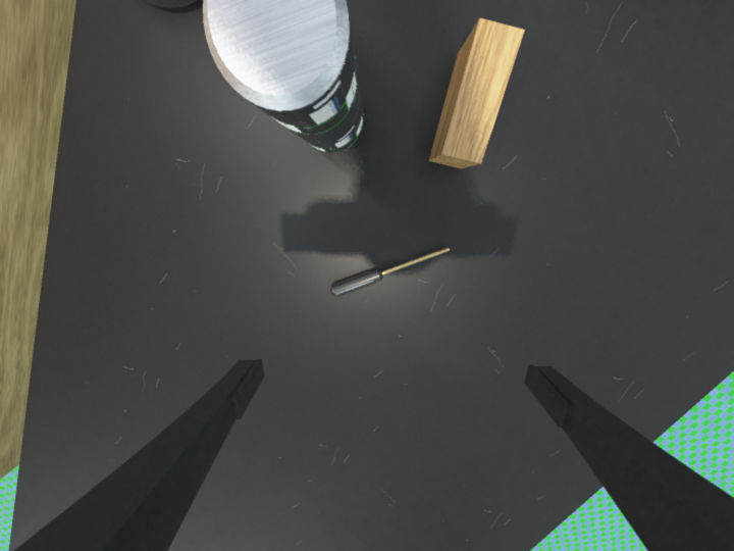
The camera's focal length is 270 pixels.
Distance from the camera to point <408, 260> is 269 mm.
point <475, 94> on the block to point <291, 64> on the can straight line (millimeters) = 139
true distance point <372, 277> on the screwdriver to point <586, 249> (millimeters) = 211
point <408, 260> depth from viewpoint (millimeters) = 269
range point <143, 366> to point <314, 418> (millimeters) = 214
